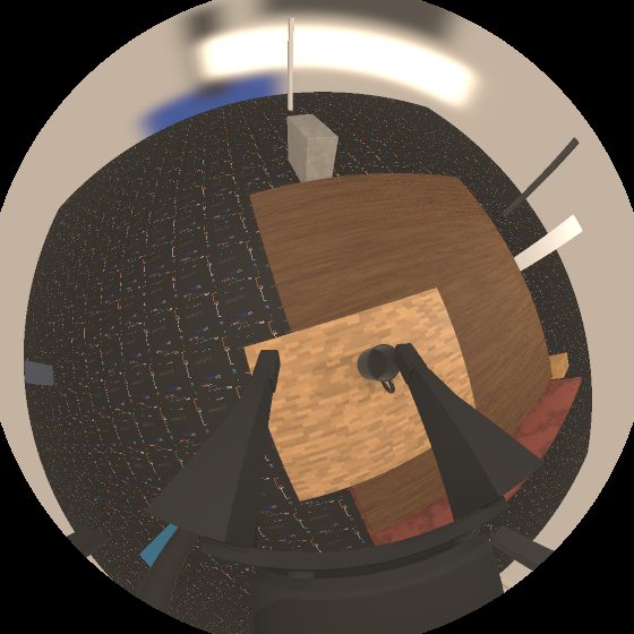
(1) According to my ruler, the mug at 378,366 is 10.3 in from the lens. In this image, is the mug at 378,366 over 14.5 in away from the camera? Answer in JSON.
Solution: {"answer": false}
